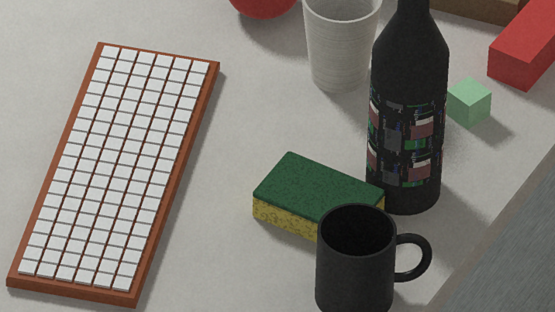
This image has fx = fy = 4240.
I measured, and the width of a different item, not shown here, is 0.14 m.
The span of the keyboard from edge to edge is 0.13 m.
